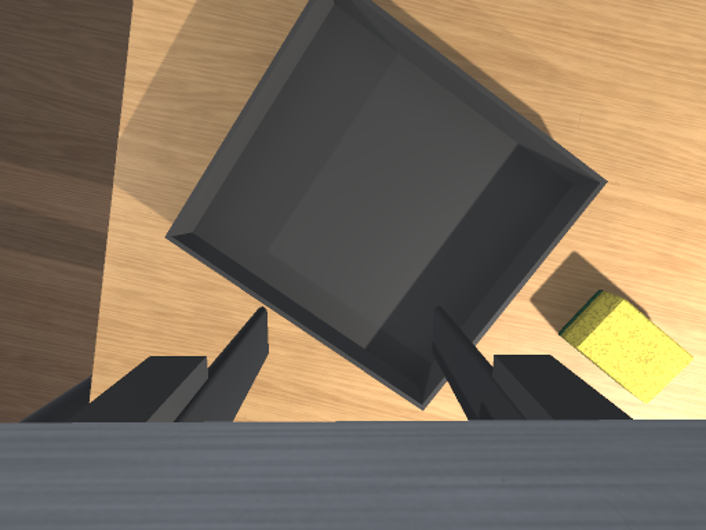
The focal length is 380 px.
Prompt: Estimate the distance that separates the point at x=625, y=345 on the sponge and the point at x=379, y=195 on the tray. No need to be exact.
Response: 29 cm.

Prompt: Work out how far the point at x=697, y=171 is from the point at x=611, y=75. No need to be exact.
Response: 14 cm.

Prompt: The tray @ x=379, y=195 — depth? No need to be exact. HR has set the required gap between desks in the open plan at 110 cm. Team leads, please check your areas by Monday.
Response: 40 cm.

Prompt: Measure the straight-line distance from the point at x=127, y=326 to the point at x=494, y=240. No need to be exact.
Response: 42 cm.

